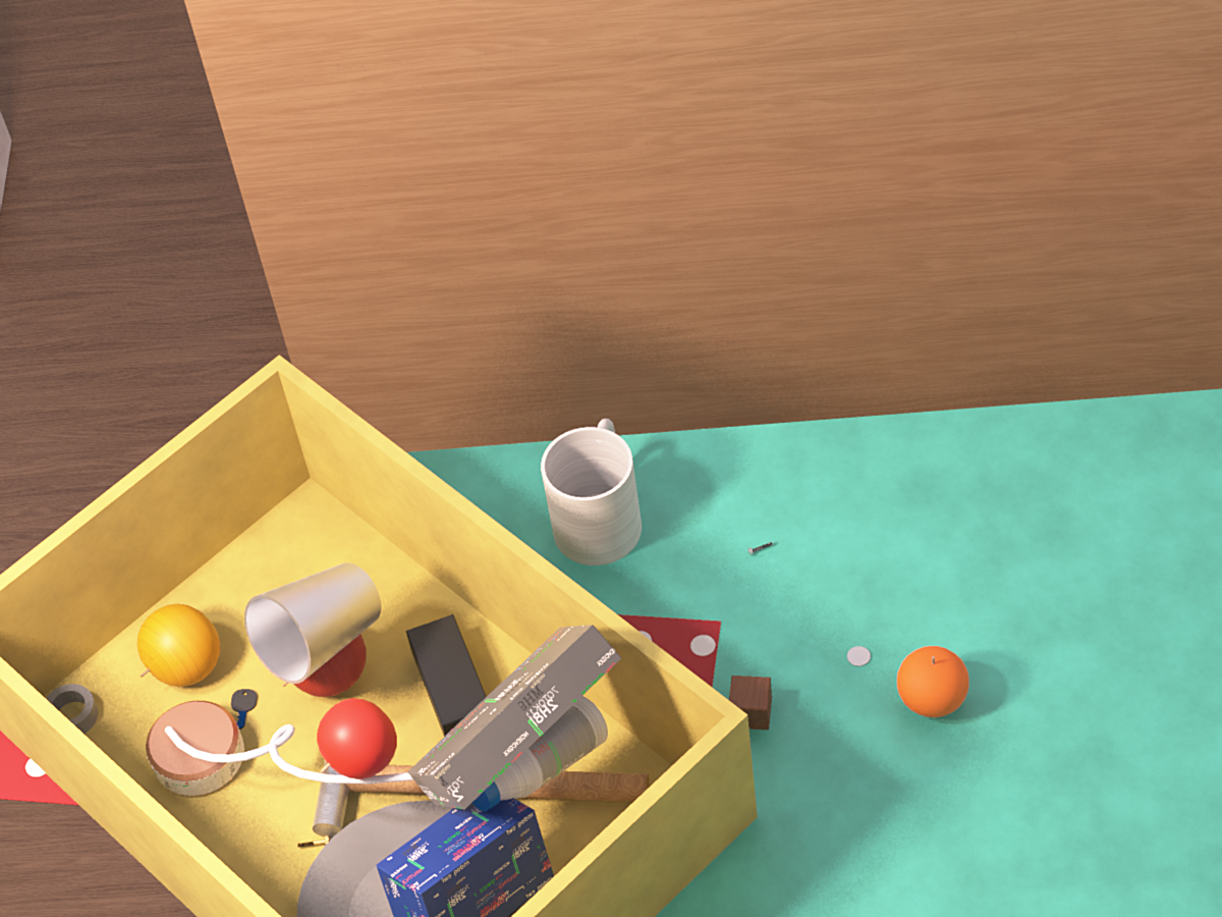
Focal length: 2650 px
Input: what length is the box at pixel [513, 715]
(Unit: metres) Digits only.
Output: 0.2
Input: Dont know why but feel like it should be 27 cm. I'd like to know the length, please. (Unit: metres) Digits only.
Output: 0.2
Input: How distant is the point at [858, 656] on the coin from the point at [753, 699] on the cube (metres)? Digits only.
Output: 0.12
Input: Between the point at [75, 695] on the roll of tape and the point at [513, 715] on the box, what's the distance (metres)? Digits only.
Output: 0.5
